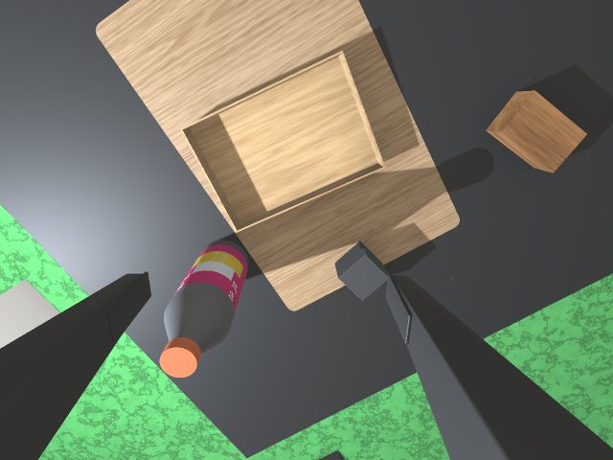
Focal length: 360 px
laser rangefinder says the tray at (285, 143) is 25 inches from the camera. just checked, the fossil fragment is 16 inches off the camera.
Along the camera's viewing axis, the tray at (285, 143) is 25 inches out.
